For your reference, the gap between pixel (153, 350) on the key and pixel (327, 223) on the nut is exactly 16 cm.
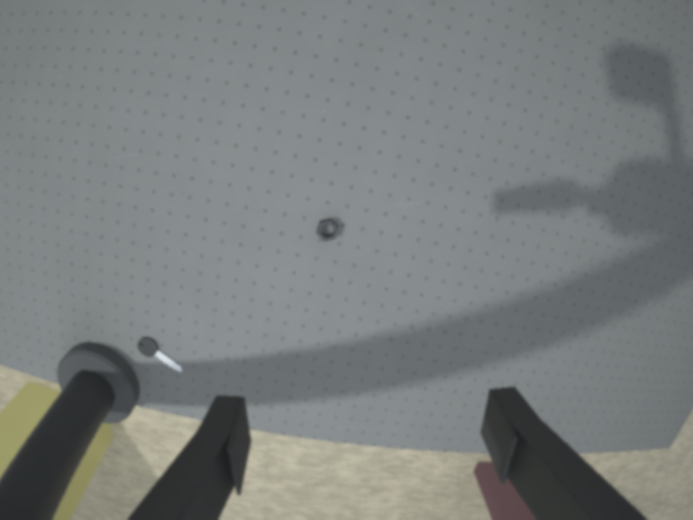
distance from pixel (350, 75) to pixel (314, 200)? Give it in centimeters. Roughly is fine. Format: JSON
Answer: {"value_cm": 8}
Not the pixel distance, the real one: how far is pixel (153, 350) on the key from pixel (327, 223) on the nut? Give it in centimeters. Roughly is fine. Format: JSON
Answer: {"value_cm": 16}
